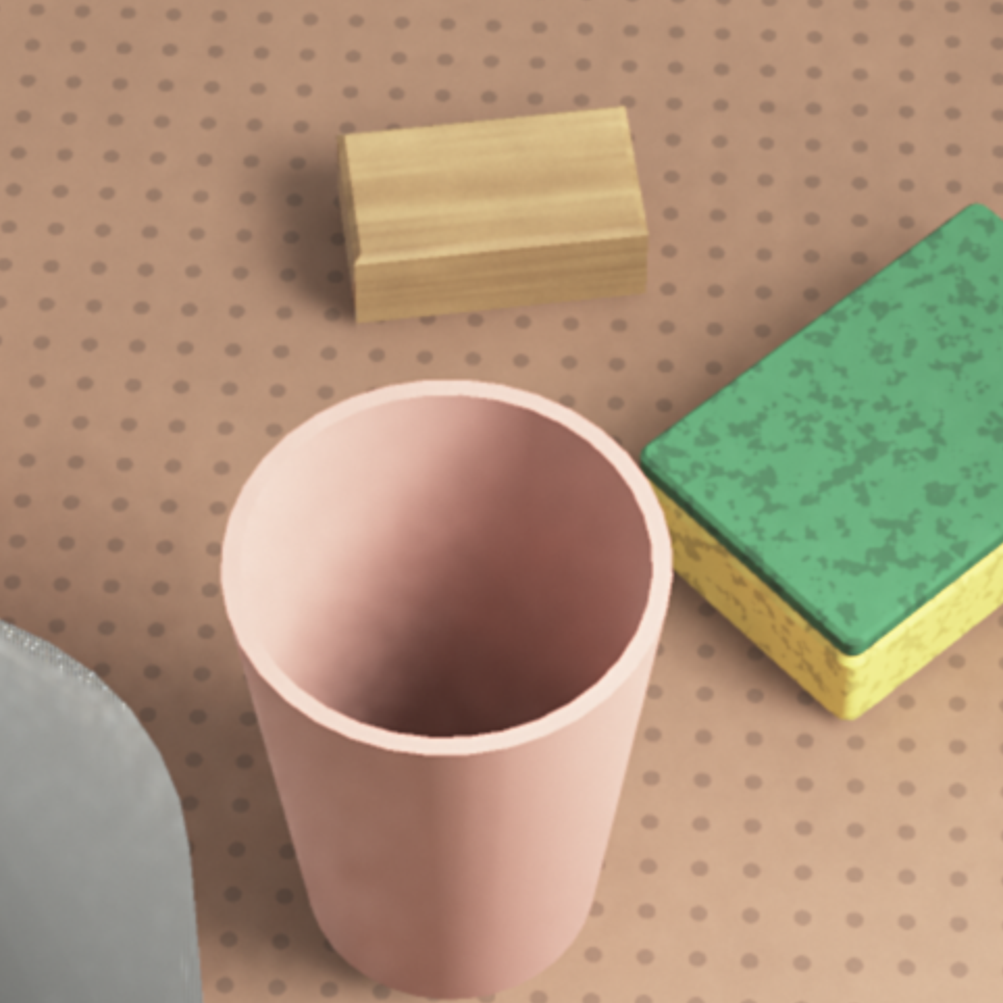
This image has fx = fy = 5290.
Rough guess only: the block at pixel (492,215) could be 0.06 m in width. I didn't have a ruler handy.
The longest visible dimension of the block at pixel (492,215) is 0.06 m.
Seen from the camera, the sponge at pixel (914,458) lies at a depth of 0.97 m.
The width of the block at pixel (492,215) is 0.04 m.
